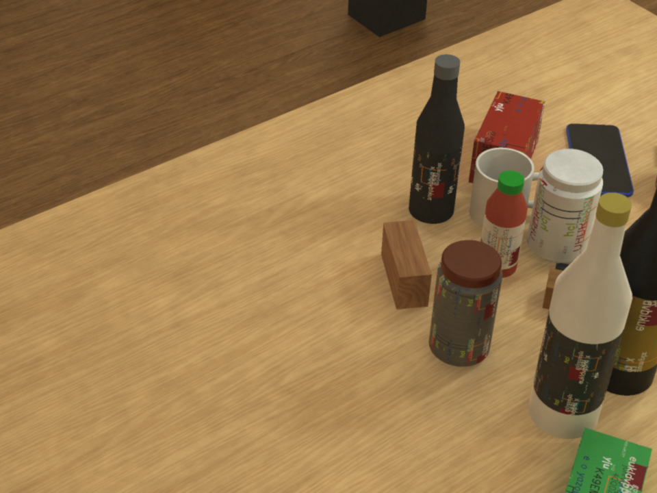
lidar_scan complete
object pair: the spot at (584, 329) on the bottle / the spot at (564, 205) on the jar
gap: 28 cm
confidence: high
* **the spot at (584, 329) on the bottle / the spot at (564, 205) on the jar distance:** 28 cm.
